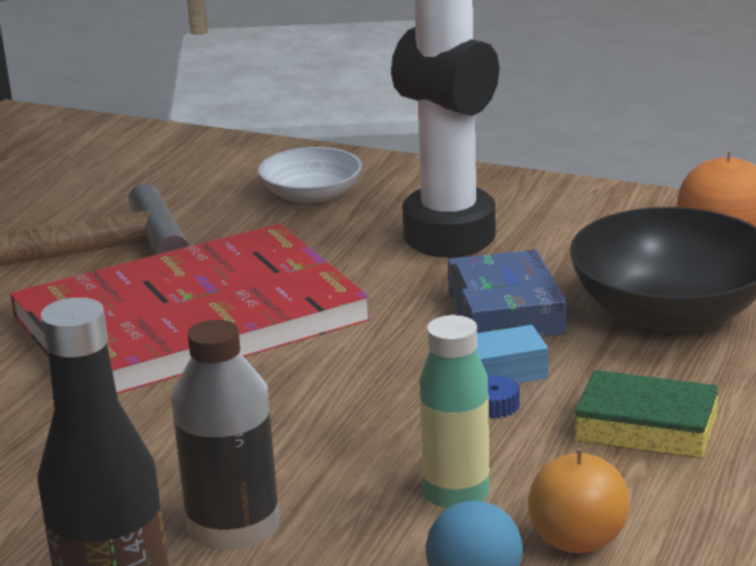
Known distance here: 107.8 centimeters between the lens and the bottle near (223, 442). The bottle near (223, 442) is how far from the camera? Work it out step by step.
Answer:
Depth = 107.8 cm (your figure)
No estimate is needed, so the answer is 107.8 cm.
